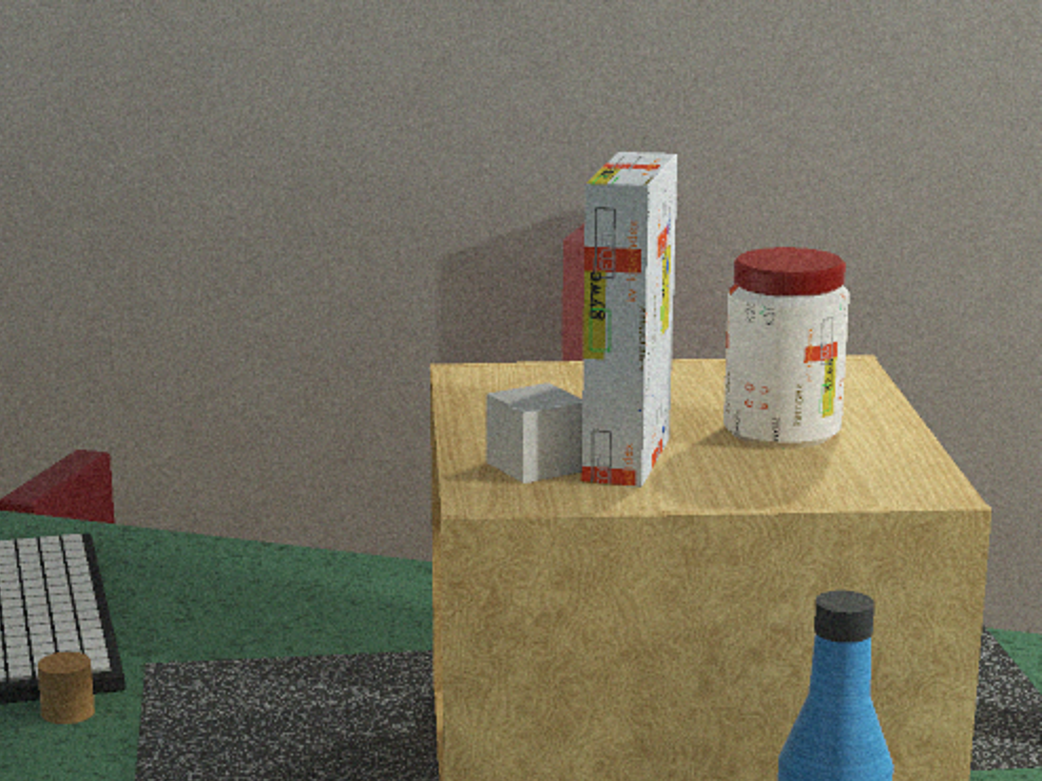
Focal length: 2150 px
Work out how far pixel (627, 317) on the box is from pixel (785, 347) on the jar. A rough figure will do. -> I'd say 12 cm.
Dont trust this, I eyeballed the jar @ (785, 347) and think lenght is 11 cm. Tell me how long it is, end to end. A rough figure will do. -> Estimated 12 cm.
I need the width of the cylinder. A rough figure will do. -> About 4 cm.
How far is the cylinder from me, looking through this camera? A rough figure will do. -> Close to 152 cm.
